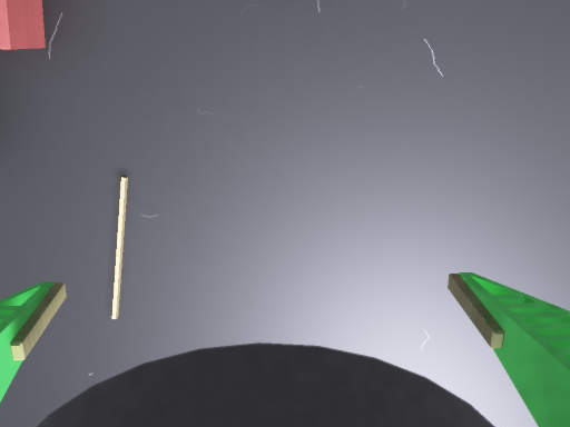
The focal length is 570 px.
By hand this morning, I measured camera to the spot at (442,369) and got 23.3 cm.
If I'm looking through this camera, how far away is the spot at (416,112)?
Approximately 20.2 cm
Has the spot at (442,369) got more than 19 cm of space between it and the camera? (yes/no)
Yes
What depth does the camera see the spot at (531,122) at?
Approximately 20.4 cm
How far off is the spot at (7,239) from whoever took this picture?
Approximately 21.2 cm
